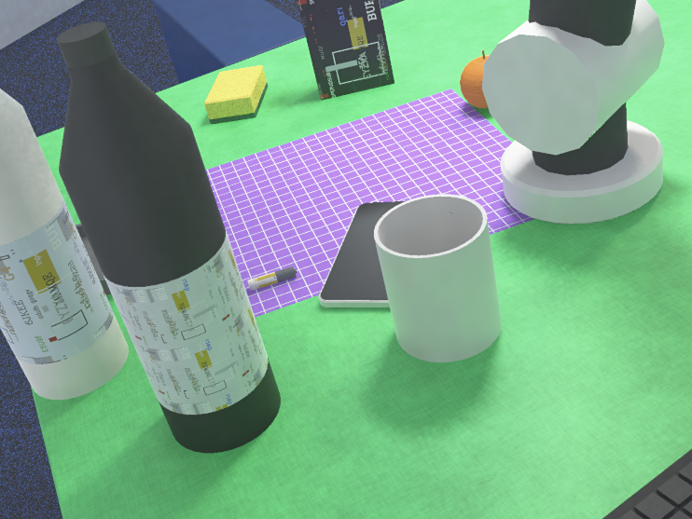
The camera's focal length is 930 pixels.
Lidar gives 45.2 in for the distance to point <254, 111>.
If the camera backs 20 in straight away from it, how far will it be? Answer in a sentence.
Going by the figure you gave, it's 65.2 in.
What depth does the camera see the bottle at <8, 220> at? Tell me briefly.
26.5 in from the camera.
